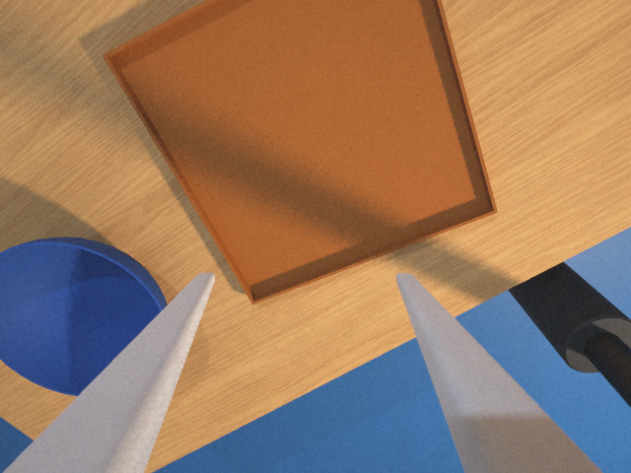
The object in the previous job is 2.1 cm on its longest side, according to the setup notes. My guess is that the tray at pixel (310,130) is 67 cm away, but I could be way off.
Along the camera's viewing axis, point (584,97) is 39.2 cm out.
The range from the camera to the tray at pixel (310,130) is 40.1 cm.
